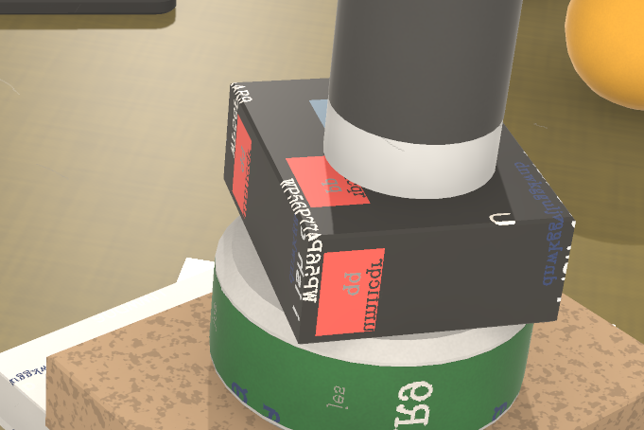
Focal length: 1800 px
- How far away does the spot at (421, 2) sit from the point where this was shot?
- 40.9 centimetres.
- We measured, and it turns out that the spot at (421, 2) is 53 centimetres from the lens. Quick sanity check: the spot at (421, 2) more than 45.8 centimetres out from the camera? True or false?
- True.
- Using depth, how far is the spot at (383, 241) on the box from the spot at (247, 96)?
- 9.3 centimetres.
